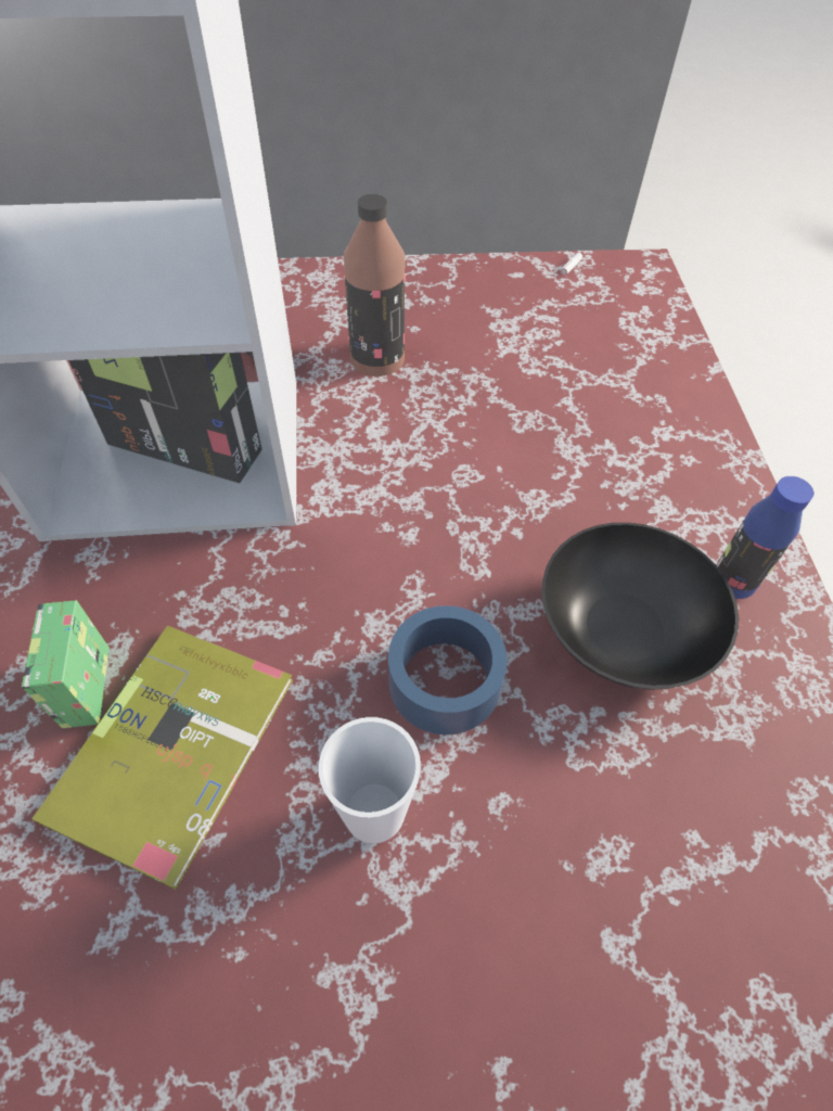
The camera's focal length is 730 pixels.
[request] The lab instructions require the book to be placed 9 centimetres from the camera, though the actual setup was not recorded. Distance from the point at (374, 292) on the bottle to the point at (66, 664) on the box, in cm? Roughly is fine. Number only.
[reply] 49
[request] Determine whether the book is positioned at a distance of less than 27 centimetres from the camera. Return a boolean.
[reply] False
